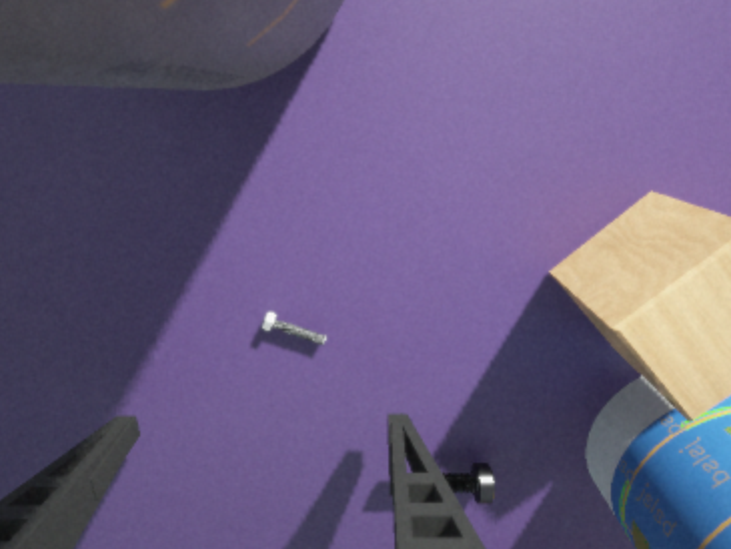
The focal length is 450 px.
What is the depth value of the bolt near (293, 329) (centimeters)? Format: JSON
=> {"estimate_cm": 12.5}
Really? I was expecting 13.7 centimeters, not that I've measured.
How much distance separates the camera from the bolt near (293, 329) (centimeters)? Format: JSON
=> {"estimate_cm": 12.5}
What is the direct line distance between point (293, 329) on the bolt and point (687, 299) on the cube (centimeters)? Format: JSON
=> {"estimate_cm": 9.4}
